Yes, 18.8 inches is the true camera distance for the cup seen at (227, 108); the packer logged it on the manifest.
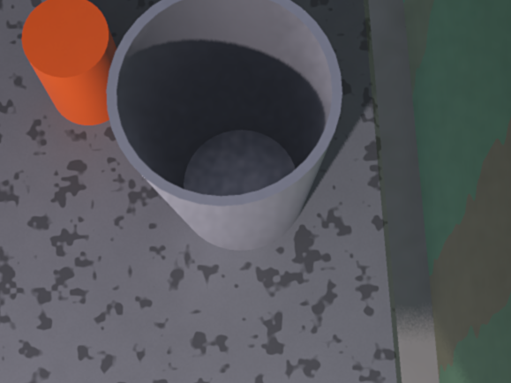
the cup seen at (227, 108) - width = 2.9 inches
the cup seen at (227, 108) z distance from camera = 18.8 inches
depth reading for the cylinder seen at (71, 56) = 17.8 inches
